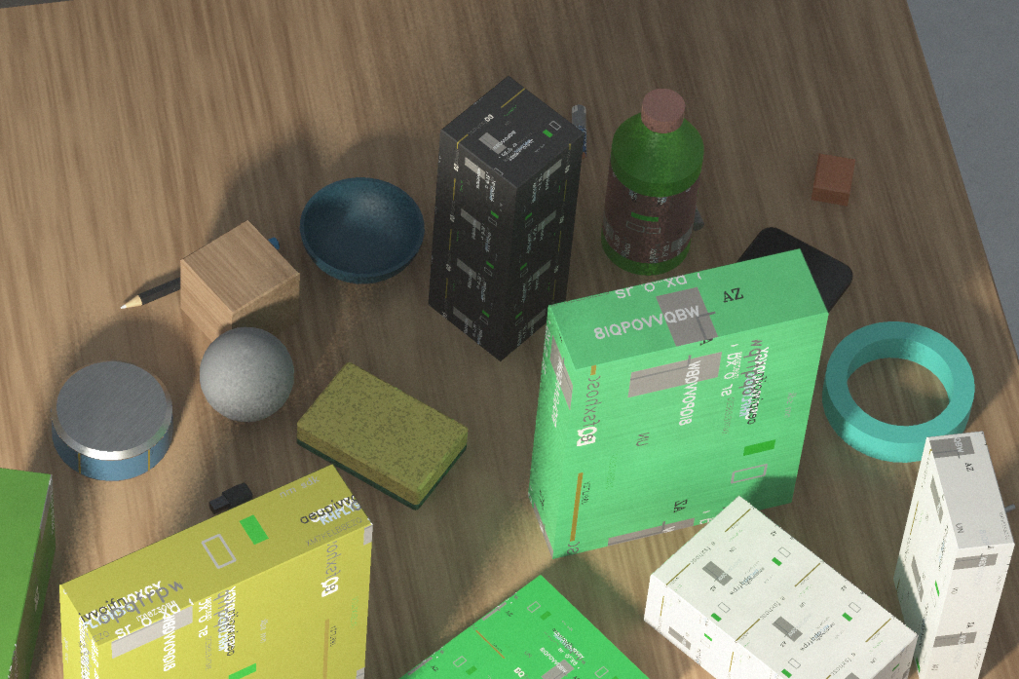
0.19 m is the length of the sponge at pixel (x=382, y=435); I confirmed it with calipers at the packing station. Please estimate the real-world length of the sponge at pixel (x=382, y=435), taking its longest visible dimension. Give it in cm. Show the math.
Actual size ≈ 19.0 cm (given)
Answer: 19.0 cm
